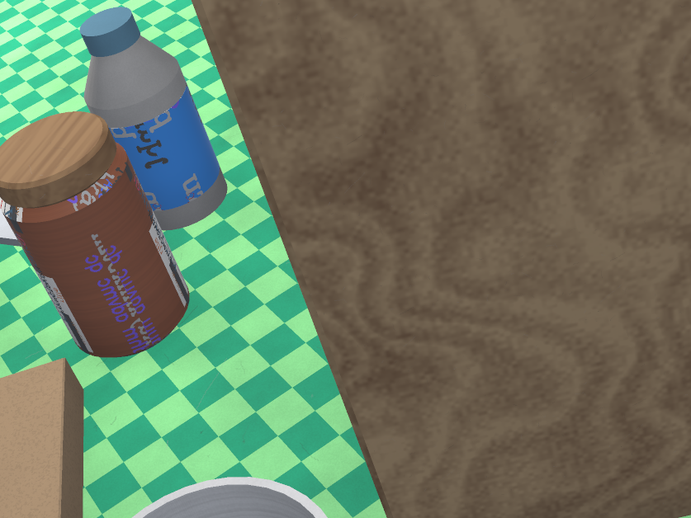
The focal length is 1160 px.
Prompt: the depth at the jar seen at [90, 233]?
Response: Roughly 543 mm.

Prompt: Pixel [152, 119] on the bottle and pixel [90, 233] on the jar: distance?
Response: Roughly 109 mm.

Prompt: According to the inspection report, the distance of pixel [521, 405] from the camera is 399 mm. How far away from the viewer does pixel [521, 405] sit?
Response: 399 mm.

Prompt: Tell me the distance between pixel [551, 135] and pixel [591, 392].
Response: Roughly 107 mm.

